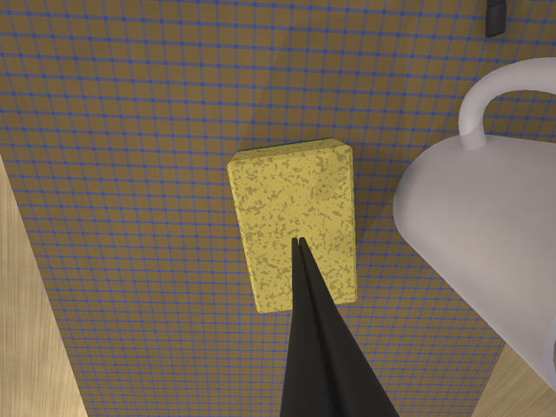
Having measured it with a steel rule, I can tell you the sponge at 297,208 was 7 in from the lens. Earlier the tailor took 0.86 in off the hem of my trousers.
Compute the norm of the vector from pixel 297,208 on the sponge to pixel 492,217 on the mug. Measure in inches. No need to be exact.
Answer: 4 in
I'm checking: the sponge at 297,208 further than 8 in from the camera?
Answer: No.
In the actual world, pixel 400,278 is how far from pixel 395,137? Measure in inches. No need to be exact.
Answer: I get 5 in.
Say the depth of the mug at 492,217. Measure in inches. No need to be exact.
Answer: 5 in.
